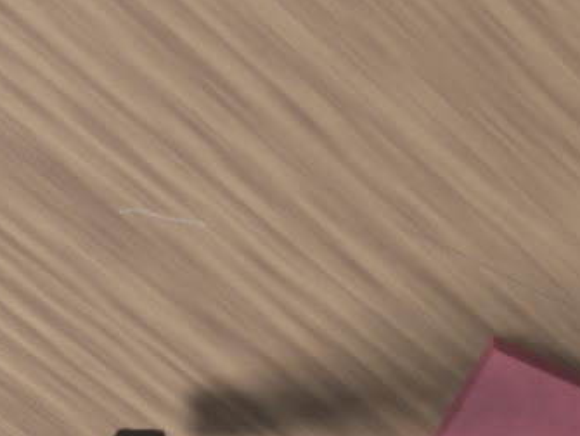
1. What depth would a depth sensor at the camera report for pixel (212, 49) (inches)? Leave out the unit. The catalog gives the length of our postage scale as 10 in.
4.7
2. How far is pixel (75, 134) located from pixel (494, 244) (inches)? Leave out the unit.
2.6
